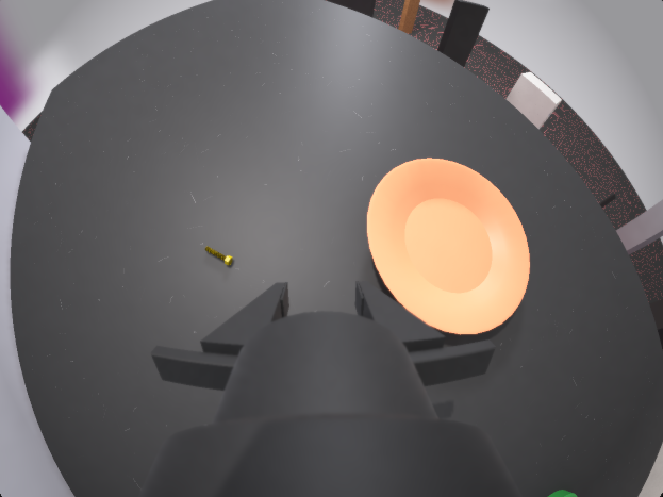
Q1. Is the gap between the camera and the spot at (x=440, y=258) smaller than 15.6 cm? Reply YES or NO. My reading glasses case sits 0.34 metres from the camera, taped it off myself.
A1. NO.

